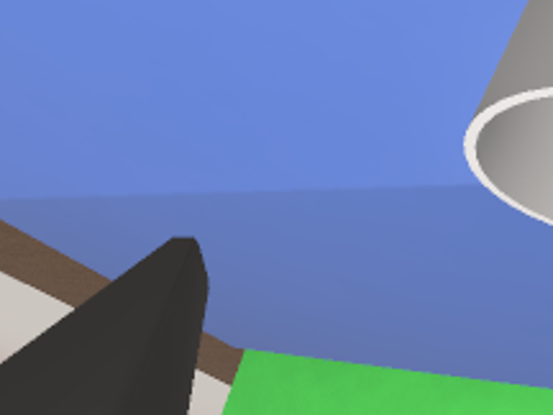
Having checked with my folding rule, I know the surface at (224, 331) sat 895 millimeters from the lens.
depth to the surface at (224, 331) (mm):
895
